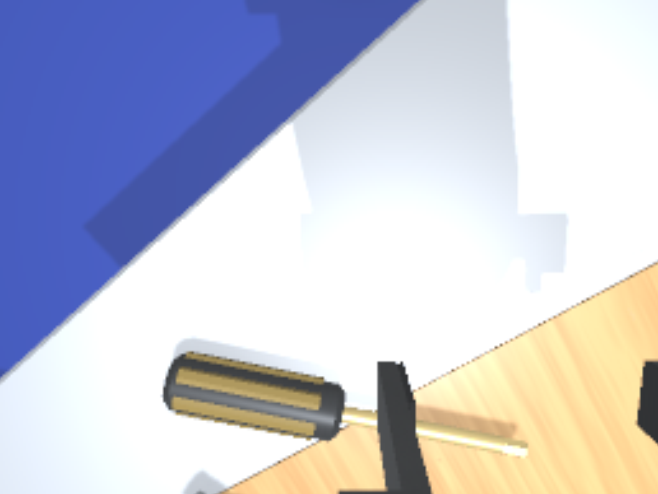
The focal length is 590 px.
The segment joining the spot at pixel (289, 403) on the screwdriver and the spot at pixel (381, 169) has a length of 10 cm.
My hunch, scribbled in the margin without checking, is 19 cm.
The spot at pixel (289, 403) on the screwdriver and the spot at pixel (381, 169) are 10 cm apart.
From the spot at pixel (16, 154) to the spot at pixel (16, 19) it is 21.6 cm.
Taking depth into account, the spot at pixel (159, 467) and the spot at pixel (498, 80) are 21.9 cm apart.
